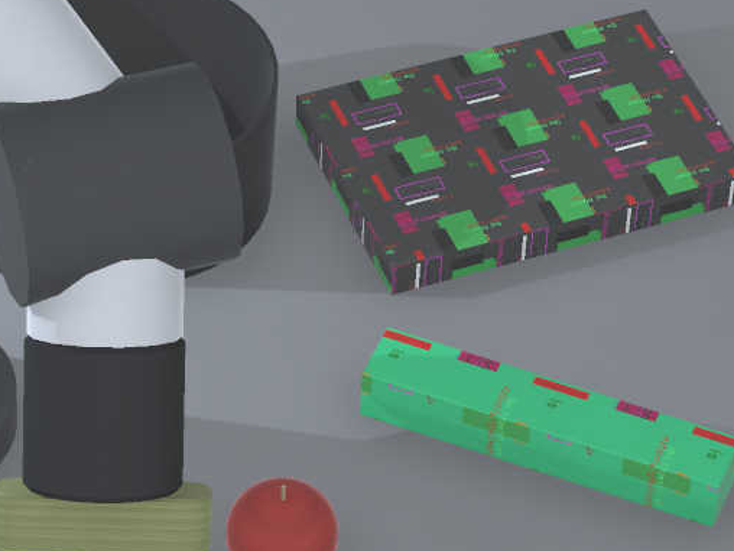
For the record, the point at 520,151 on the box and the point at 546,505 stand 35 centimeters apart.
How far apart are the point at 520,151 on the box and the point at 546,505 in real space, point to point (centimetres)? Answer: 35
